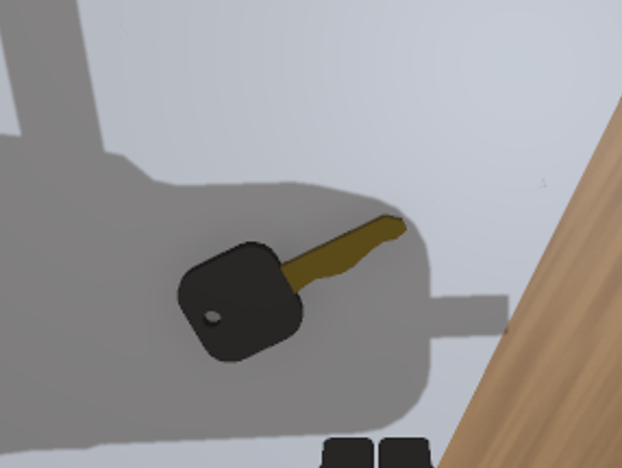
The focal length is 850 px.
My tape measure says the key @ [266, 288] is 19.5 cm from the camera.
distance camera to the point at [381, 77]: 18.1 cm.
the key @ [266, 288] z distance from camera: 19.5 cm.
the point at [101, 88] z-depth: 18.3 cm.
